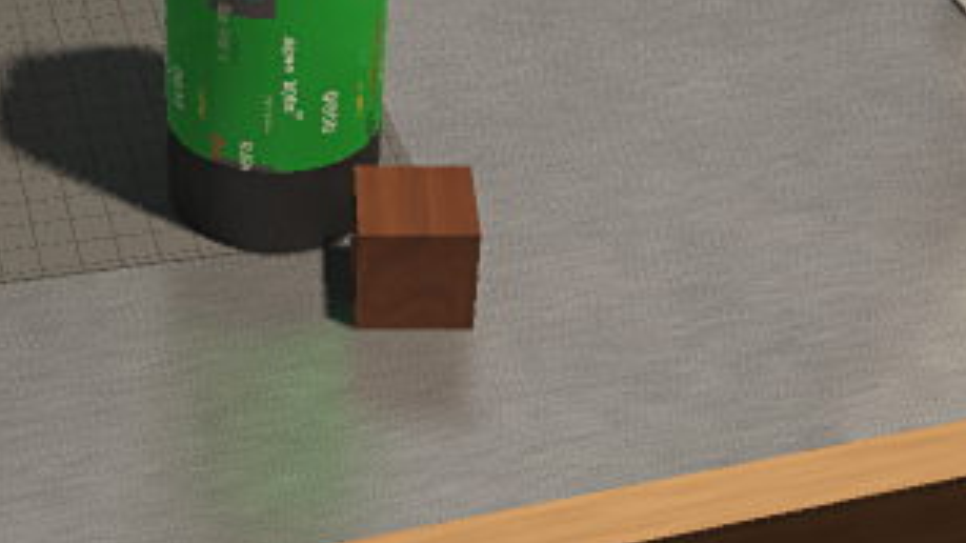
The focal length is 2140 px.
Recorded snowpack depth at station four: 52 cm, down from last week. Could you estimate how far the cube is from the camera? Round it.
81 cm

